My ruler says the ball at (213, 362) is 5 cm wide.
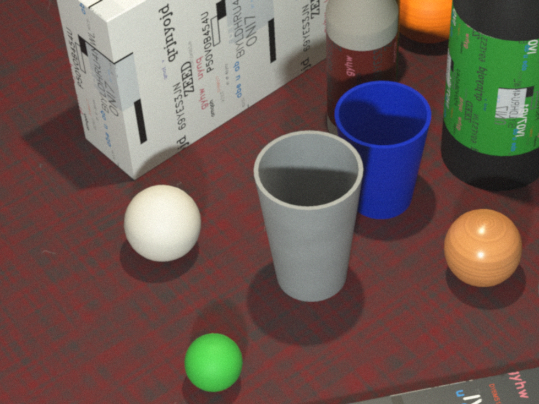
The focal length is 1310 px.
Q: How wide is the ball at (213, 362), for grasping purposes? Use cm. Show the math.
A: Real span ≈ 5.0 cm (your figure)
There's nothing to calculate: the width is 5.0 cm.
